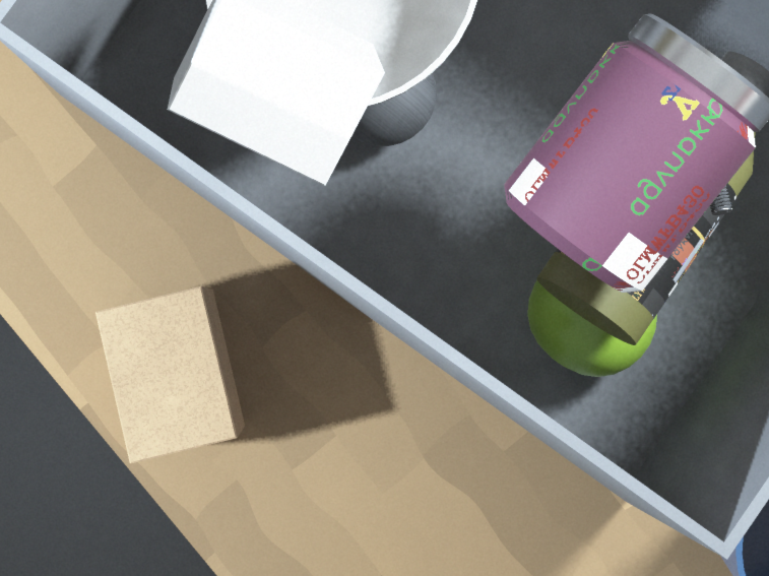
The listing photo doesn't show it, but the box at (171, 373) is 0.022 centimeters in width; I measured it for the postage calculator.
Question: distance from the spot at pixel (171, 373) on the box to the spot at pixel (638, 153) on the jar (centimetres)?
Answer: 25.4 centimeters.

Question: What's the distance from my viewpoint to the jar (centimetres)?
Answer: 71.4 centimeters.

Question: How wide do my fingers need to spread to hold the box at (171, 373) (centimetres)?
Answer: That 0.022 centimeters doesn't fit this picture. I'd estimate 5.8 centimeters.

